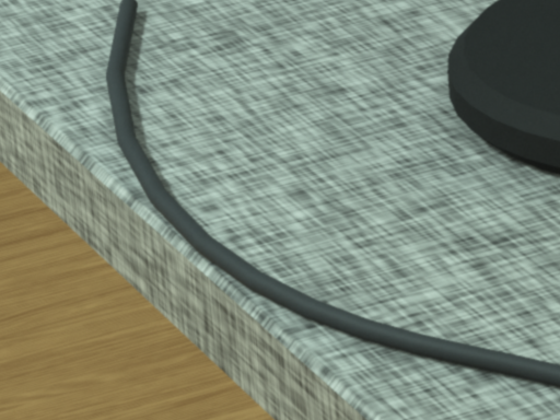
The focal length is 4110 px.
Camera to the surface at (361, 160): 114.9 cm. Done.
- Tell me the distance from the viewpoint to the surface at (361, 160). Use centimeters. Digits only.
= 114.9
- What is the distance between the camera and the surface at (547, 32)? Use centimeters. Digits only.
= 117.7
